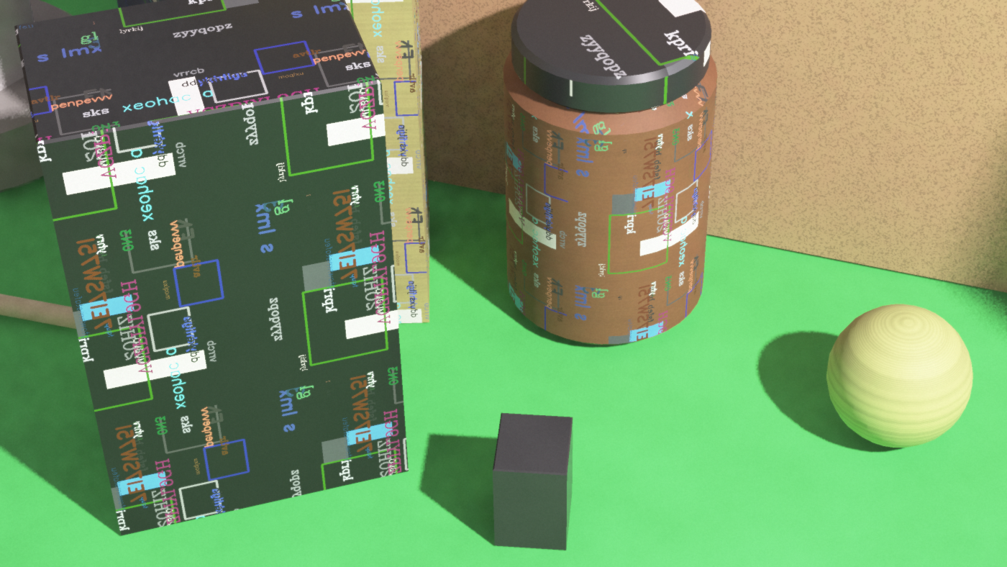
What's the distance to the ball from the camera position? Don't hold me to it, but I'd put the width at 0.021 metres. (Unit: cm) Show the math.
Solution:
True size ≈ 4.8 cm
Edge pixels: (848, 325), (950, 426)
Apparent size = √((950 - 848)² + (426 - 325)²) = 144 px
Focal length ≈ 1910 px
Depth = focal length · true size / apparent size = 1910 · 4.8 / 144 = 63.7 cm
